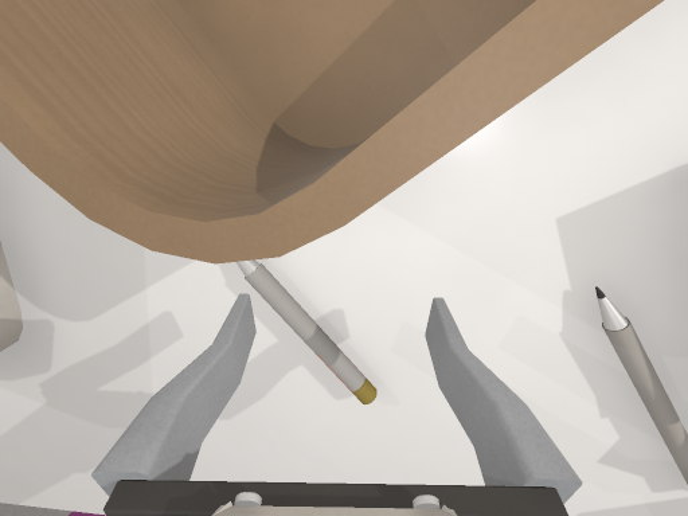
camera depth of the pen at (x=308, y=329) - 161 millimetres
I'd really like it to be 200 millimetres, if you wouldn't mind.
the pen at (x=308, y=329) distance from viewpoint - 161 millimetres
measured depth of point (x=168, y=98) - 84 millimetres
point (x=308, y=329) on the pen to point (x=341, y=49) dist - 118 millimetres
